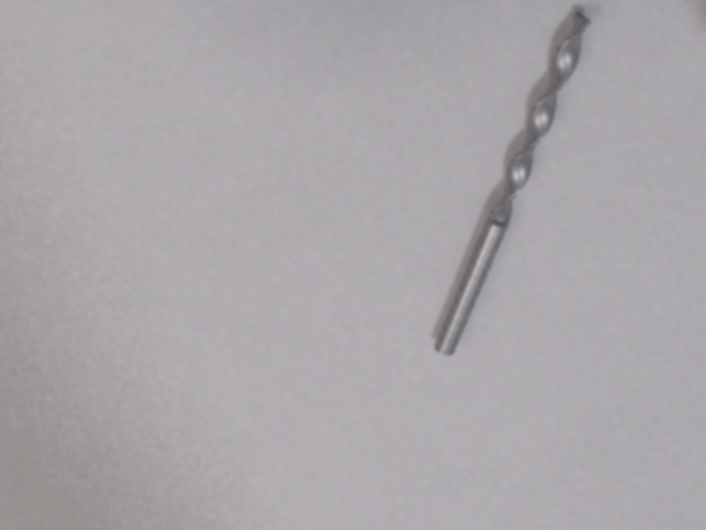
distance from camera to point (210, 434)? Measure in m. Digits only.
0.183

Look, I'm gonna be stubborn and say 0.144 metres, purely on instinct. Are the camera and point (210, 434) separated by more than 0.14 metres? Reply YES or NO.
YES

